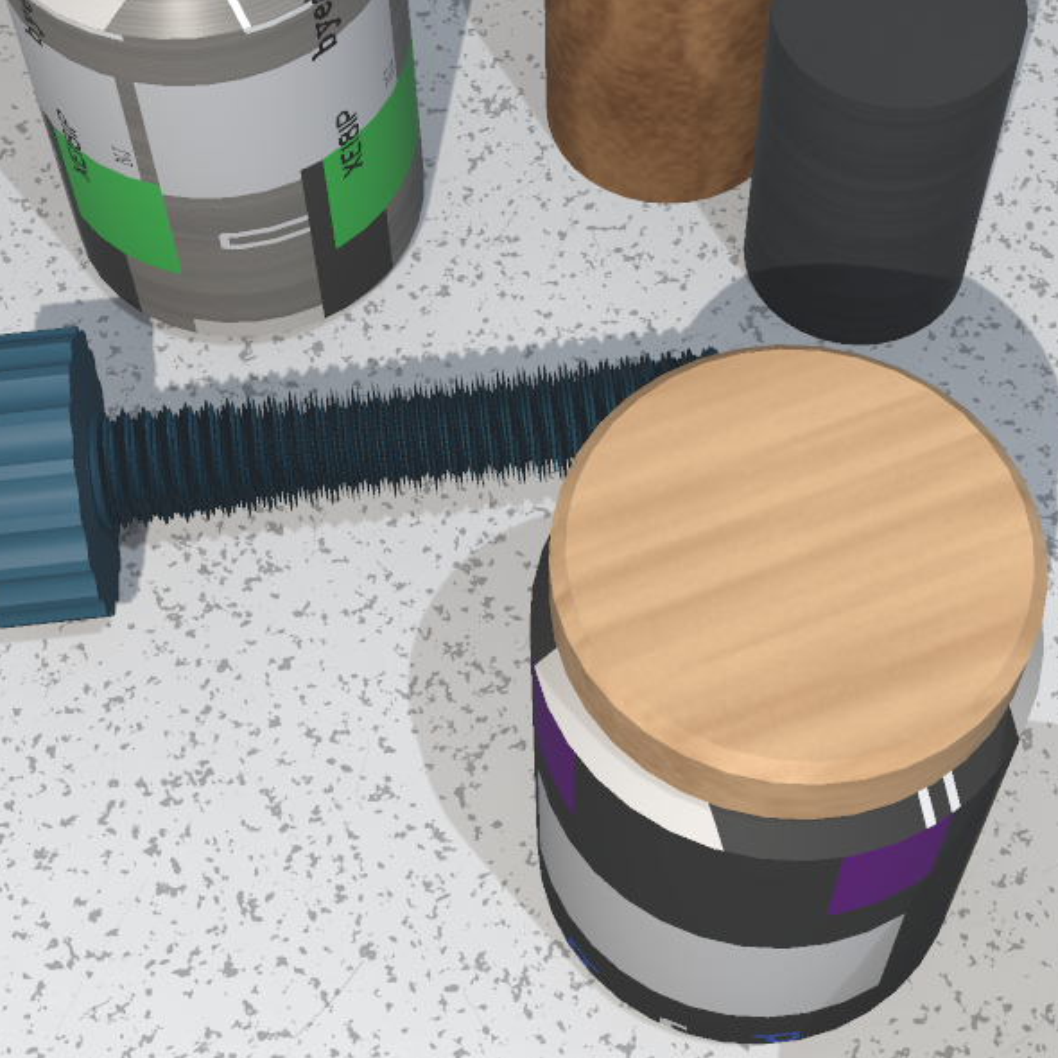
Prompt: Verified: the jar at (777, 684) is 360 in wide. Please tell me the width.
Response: That 360 in doesn't fit this picture. I'd estimate 2.5 in.

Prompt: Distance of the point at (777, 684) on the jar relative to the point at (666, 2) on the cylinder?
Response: Roughly 6.1 in in a straight line.

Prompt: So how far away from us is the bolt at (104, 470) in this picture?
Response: That's 15 in.

